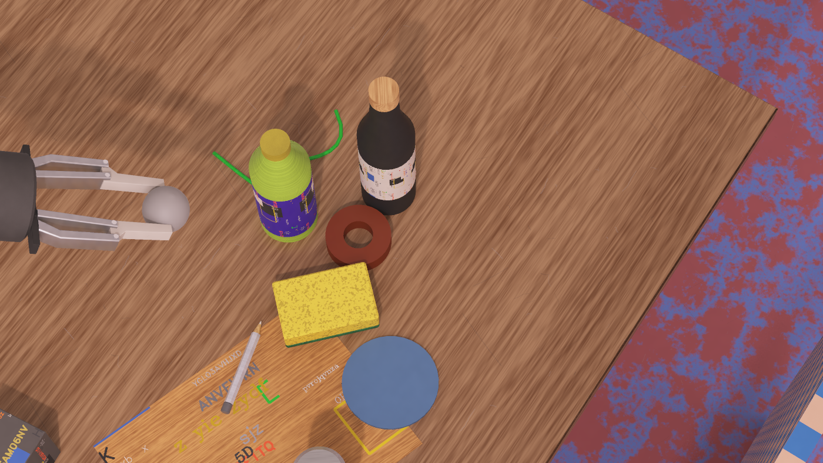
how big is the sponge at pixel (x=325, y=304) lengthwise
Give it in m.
approximately 0.1 m
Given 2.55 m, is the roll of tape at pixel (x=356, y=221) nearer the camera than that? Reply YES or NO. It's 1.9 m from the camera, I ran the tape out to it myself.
YES
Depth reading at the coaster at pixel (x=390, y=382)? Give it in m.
approximately 1.84 m
